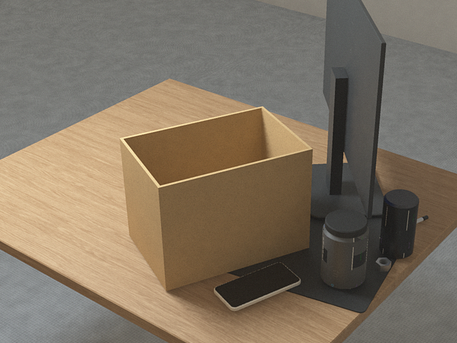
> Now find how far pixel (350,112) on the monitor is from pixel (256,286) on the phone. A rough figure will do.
39 cm
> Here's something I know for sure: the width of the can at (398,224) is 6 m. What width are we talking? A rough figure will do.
About 6 cm, going by the photo. Is 6 m a typo?
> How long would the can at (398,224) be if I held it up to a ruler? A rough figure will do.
13 cm
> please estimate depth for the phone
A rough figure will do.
151 cm
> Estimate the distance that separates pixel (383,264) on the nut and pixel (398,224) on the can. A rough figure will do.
8 cm
